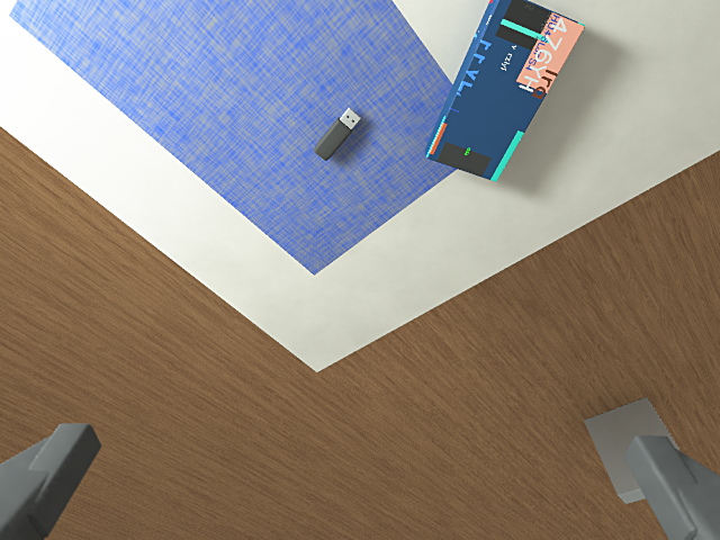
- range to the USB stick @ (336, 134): 344 mm
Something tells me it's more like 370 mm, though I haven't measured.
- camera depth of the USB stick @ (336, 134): 344 mm
